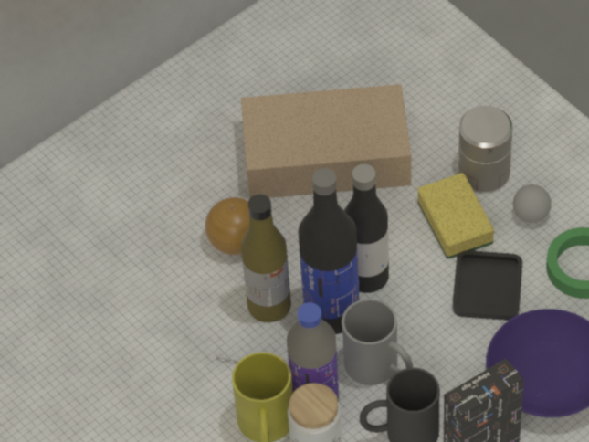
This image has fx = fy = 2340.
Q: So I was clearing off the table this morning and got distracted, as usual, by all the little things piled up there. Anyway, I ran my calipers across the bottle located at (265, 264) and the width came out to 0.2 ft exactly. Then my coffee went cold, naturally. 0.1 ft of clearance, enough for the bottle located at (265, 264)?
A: Nope.
